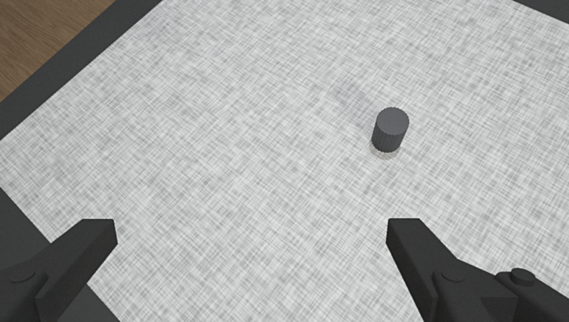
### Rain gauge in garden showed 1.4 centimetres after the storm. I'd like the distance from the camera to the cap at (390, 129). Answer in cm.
approximately 24.9 centimetres

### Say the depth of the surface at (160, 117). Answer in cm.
approximately 30.8 centimetres

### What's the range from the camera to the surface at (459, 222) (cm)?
approximately 24.9 centimetres

